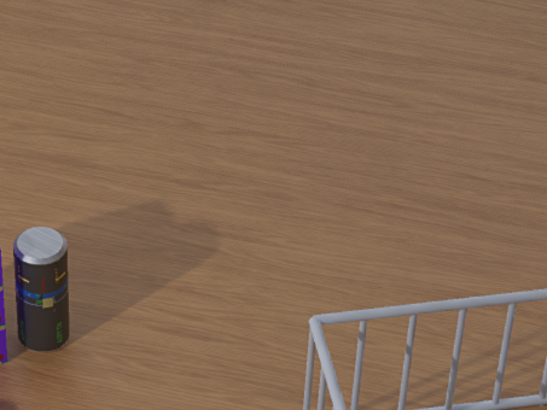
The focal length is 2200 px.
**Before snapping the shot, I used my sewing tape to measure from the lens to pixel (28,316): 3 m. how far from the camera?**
3 m

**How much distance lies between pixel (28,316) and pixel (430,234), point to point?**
0.63 m

